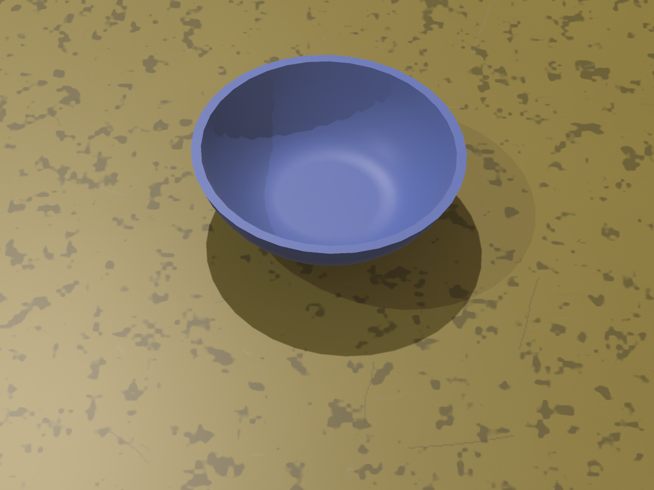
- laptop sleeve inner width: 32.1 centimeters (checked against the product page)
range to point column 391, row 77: 57.2 centimeters
